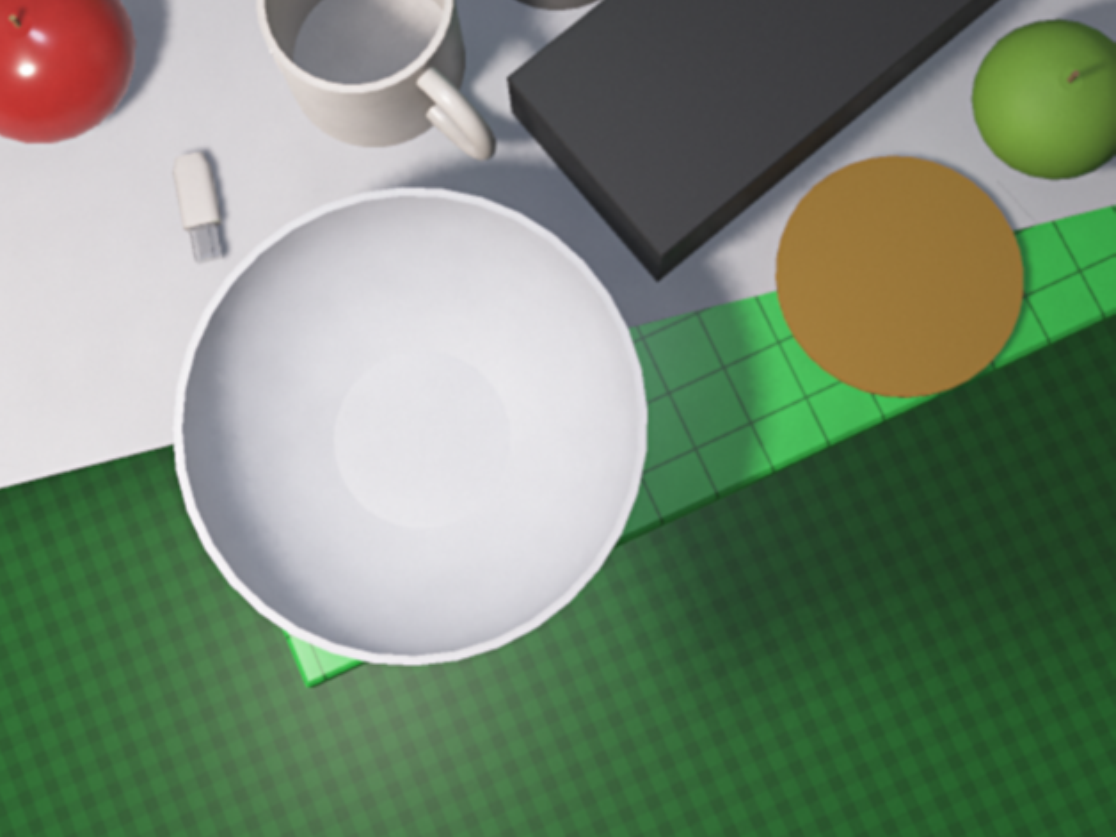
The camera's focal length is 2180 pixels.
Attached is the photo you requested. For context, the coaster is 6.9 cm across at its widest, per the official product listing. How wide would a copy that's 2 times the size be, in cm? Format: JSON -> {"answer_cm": 13.8}
